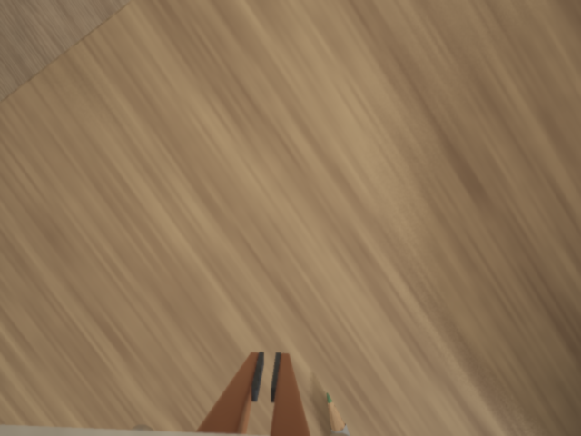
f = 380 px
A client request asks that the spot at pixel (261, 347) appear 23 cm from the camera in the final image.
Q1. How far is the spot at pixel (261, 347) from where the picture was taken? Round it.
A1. Close to 17 cm.

